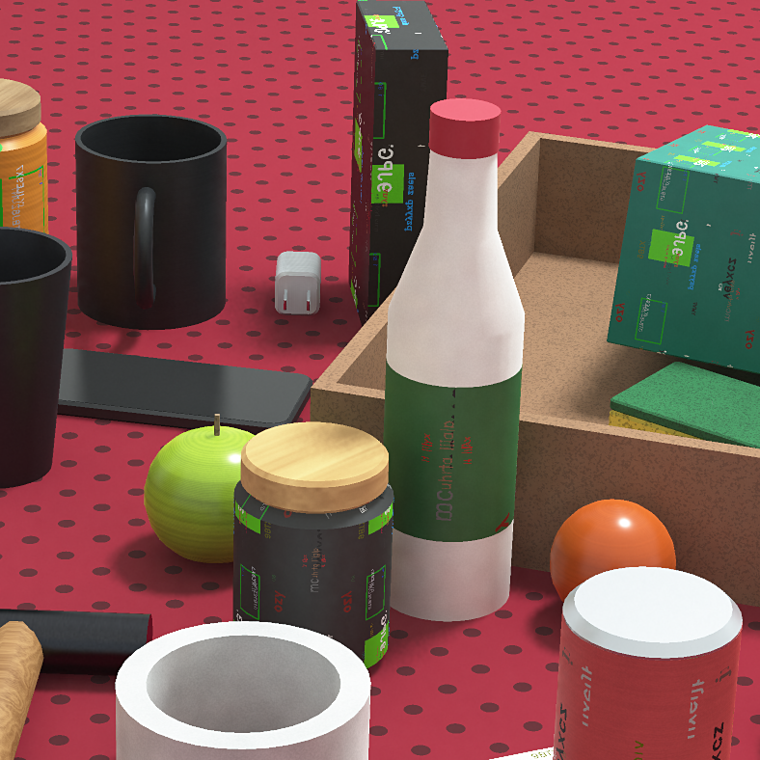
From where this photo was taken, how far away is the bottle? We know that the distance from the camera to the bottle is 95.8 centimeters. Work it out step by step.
Distance ≈ 95.8 cm (given)
So the depth is 95.8 cm.
